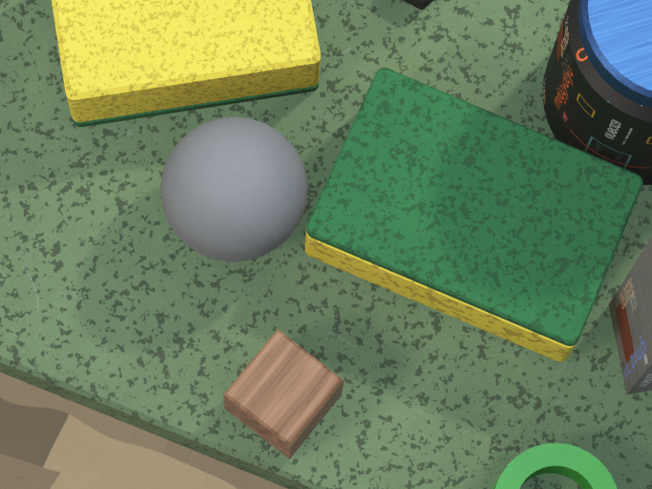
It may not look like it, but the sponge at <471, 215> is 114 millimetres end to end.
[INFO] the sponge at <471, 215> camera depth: 928 millimetres
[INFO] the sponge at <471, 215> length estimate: 114 millimetres
